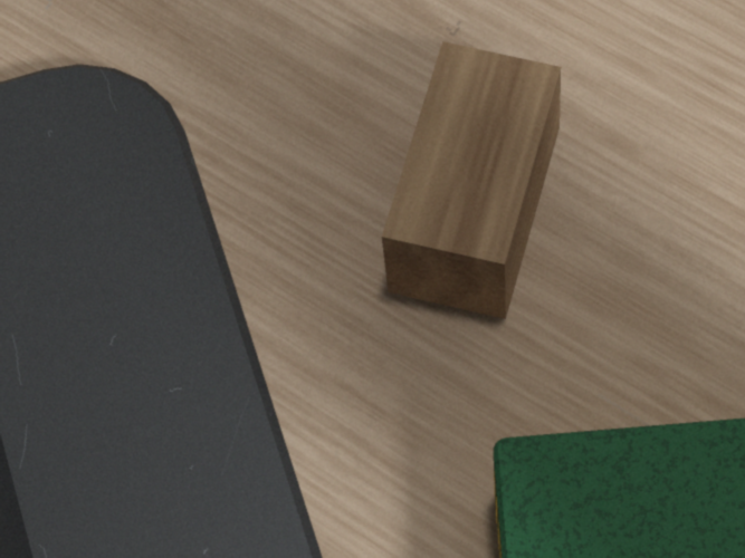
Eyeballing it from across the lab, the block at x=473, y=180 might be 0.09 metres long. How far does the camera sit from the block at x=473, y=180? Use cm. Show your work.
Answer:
Real span ~ 5.5 cm
Endpoints: (436, 303), (506, 55)
Span in the image = sqrt((506 - 436)**2 + (303 - 55)**2) = 258 px
Focal length ~ 2480 px
Depth = focal length * real span / span in the image = 2480 * 5.5 / 258 = 52.9 cm
